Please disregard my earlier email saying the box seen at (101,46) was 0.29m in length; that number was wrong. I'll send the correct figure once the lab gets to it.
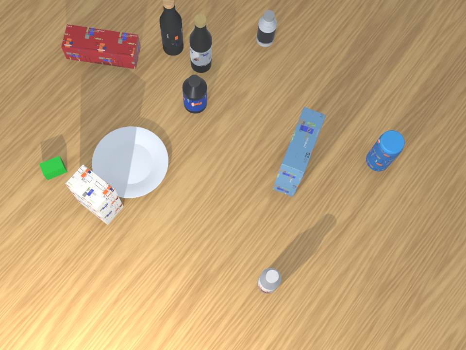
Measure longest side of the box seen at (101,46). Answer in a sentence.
The span of the box seen at (101,46) along its longest direction is 0.21m.
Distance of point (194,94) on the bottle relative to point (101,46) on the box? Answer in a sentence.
Going straight from point (101,46) on the box to point (194,94) on the bottle covers 0.31m.
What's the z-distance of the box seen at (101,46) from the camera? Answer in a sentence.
The distance between the lens and the box seen at (101,46) is 1.67m.
